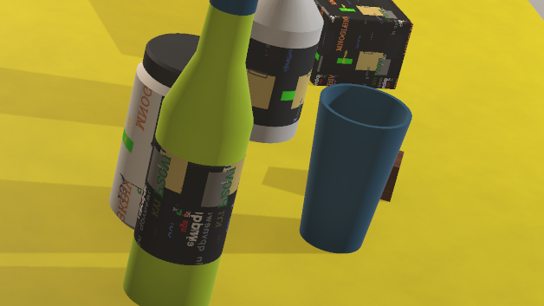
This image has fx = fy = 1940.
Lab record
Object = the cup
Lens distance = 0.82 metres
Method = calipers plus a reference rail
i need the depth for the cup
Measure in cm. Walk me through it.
Depth ≈ 82.0 cm (from the question)
There's nothing to calculate: the depth is 82.0 cm.
